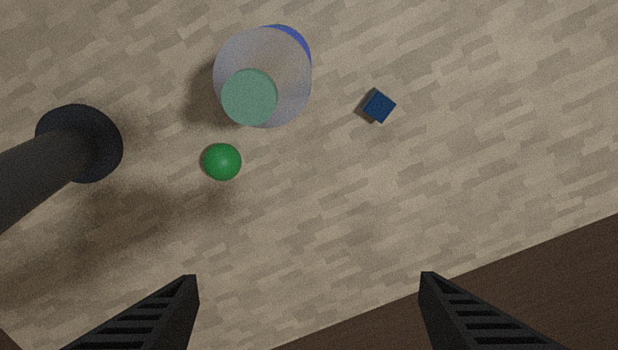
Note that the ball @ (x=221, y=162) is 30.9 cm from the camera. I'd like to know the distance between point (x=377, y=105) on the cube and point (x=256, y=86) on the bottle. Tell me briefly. 16.7 cm
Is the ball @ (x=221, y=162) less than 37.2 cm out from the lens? Yep
